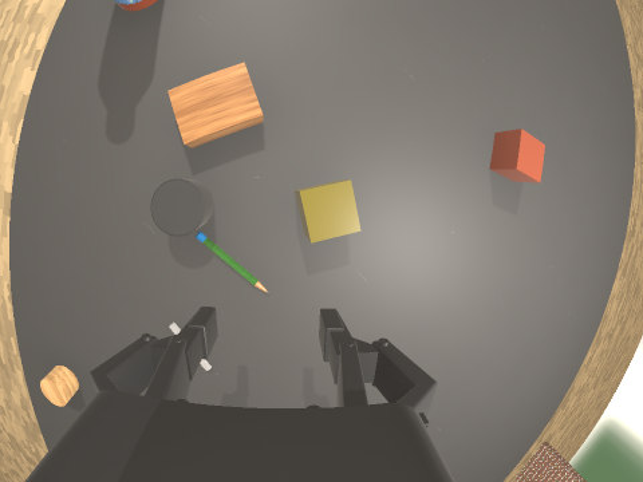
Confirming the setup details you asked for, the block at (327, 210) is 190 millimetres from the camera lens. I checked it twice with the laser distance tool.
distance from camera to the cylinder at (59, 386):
181 millimetres
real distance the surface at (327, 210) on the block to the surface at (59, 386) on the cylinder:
300 millimetres
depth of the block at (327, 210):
190 millimetres
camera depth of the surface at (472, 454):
338 millimetres
